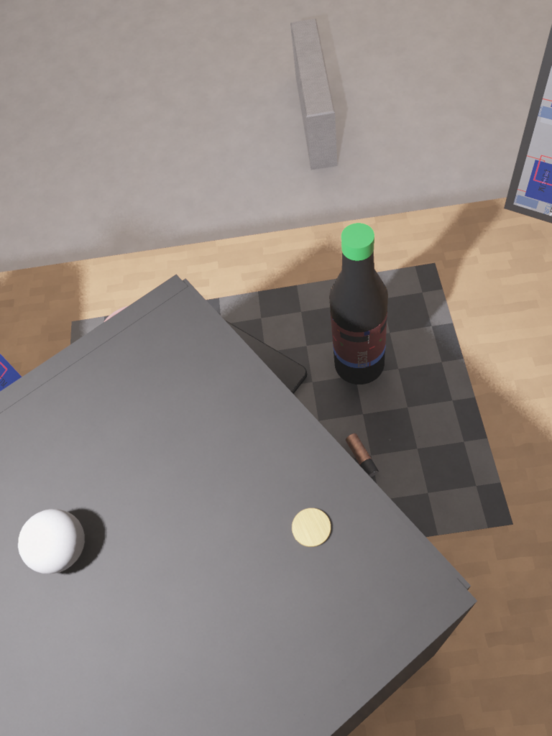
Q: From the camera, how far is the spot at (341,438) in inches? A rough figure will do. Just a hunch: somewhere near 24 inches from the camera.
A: I'd say 30 inches.
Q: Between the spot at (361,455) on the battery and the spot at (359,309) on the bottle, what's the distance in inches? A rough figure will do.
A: Roughly 7 inches in a straight line.
